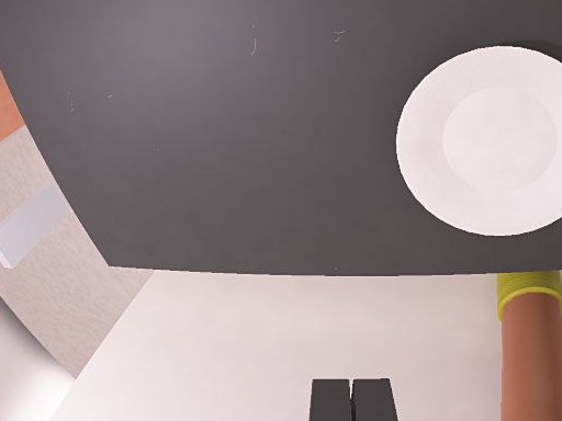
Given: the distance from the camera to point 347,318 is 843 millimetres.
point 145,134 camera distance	713 millimetres
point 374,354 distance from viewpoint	743 millimetres
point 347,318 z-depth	843 millimetres
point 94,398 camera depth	867 millimetres
